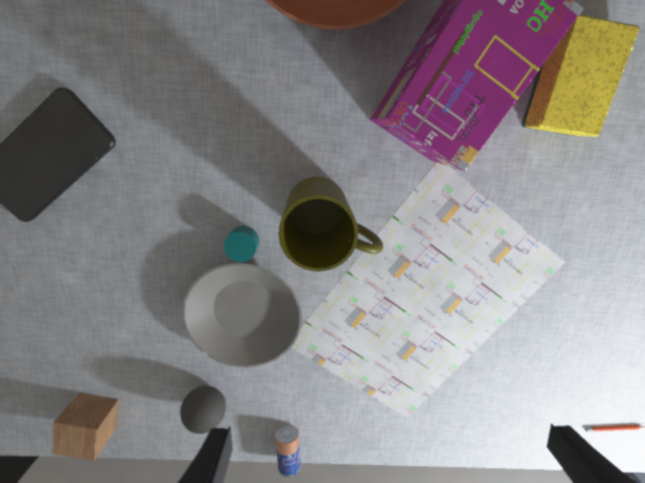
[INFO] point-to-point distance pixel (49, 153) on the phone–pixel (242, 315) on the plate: 27.2 centimeters
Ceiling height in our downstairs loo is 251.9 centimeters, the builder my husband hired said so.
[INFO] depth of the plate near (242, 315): 44.1 centimeters
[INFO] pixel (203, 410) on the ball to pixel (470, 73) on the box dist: 45.4 centimeters
